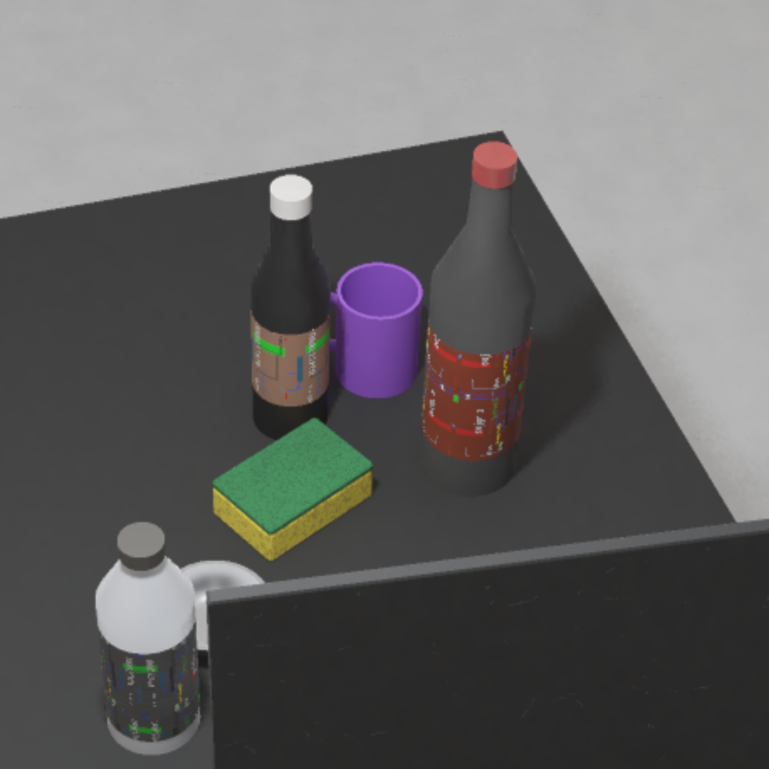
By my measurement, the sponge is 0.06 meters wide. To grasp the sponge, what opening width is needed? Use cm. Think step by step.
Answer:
True size ≈ 6.0 cm (as stated)
Answer: 6.0 cm
